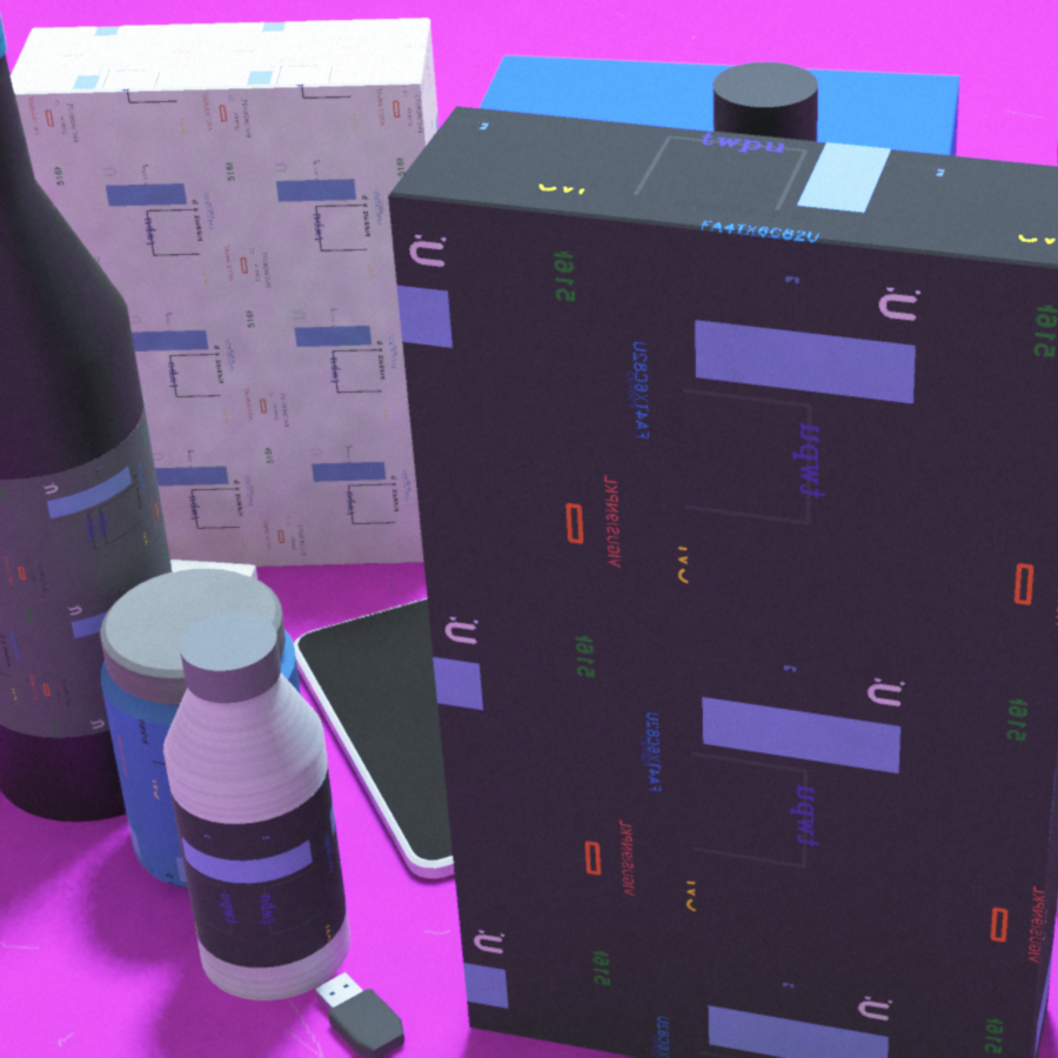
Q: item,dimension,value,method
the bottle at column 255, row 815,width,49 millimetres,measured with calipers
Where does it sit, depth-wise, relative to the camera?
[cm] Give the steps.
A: Physical span = 4.9 cm (your figure)
Endpoints: (176, 818), (330, 792)
Span in pixels = √((330 - 176)² + (818 - 792)²) = 156 px
Focal length ≈ 2520 px
Depth = focal length × physical span / span in pixels = 2520 × 4.9 / 156 = 79.2 cm
